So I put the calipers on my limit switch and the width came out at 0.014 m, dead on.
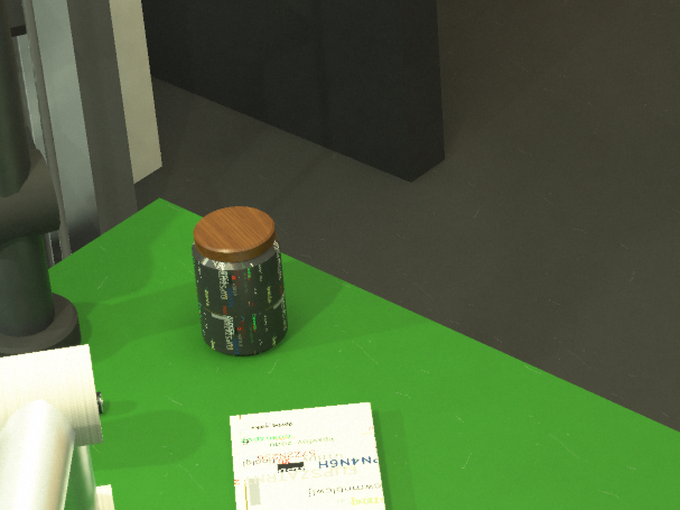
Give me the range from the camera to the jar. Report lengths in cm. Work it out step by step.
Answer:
Real span ≈ 8.2 cm
Edges: (196, 285), (282, 277)
Apparent span = √((282 - 196)² + (285 - 277)²) = 86 px
Focal length ≈ 2670 px
Distance from the camera = focal length × real span / apparent span = 2670 × 8.2 / 86 = 254.6 cm
